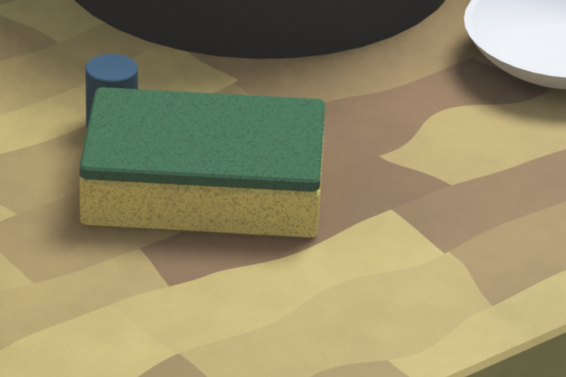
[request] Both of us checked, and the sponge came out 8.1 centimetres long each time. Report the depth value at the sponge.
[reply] 83.5 centimetres.
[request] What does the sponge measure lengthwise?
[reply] 8.1 centimetres.
